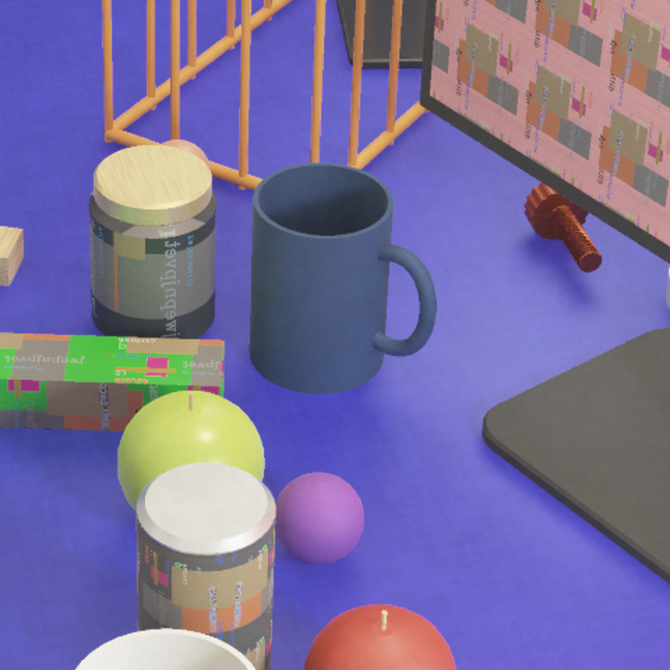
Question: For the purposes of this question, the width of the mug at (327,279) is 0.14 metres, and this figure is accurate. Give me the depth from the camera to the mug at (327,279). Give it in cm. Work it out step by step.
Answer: Real size = 14.0 cm (from the question)
Edges: (251, 278), (430, 278)
Size in pixels = 430 - 251 = 179 px
Focal length ≈ 2420 px
Distance = focal length * real size / size in pixels = 2420 * 14.0 / 179 = 189.3 cm
